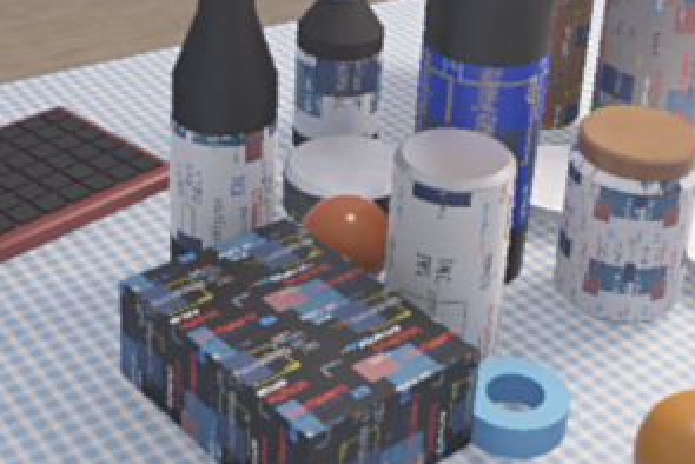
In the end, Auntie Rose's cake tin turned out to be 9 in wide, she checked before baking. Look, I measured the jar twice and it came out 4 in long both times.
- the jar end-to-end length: 4 in
